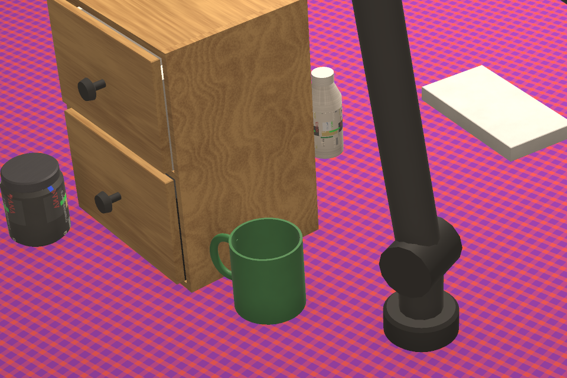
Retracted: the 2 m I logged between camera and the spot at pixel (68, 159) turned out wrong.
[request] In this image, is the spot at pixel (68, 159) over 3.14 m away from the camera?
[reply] no
